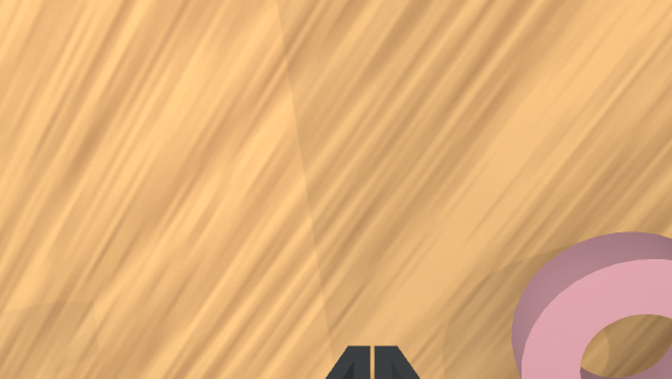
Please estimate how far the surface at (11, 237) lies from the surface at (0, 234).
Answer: 0.3 centimetres
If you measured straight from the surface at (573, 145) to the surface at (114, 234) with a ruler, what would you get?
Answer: 13.3 centimetres
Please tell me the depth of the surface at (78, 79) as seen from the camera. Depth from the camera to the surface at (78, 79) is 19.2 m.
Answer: Roughly 19.2 centimetres. The 19.2 m figure must have the wrong number or unit.
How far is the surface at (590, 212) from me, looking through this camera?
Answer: 19 centimetres
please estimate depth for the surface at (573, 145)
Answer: 18.4 centimetres
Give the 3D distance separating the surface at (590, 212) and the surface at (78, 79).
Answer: 14.5 centimetres
